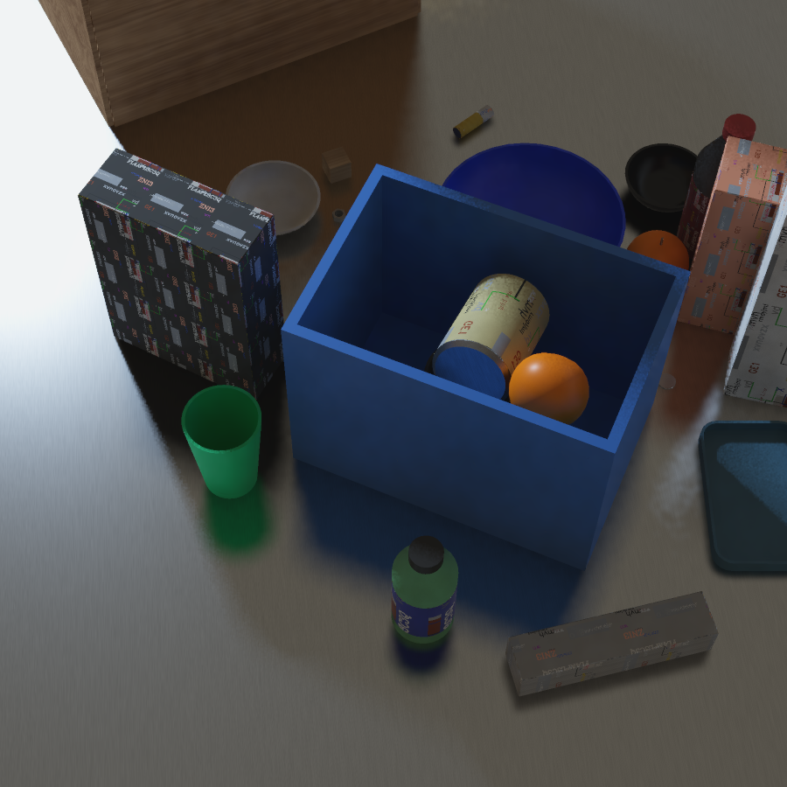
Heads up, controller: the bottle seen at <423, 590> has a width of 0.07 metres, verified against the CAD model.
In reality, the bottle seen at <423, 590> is 0.07 metres wide.
